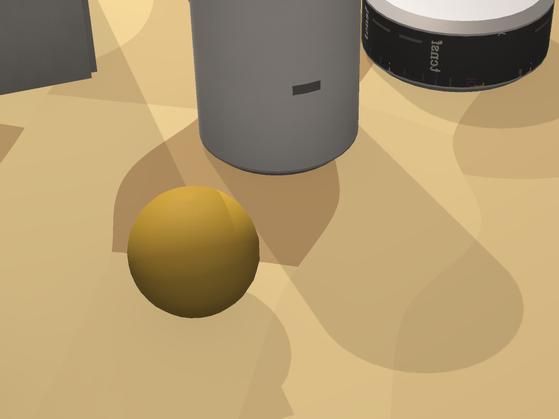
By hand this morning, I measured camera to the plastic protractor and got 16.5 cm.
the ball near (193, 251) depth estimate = 38.8 cm
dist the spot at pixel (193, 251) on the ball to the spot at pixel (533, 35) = 21 cm
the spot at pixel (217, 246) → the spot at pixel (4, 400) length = 8.4 cm
